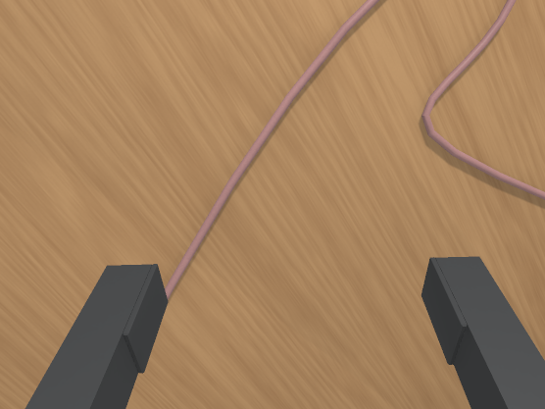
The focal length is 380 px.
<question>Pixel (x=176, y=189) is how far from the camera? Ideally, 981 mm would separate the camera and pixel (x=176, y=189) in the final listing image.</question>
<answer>About 169 mm</answer>
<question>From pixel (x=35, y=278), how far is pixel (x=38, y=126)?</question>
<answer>About 64 mm</answer>
